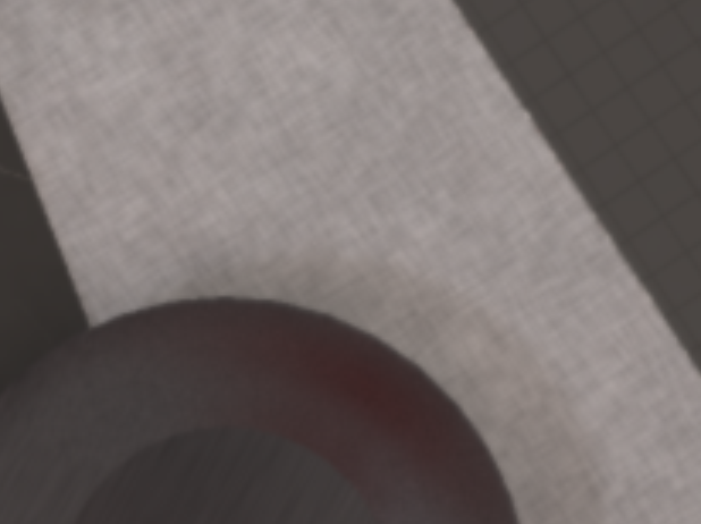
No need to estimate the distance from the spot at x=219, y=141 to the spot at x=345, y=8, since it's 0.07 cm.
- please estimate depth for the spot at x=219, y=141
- 0.425 m
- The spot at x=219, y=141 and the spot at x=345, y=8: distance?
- I think there's been a mix-up: it looks like 0.07 m, not 0.07 cm.
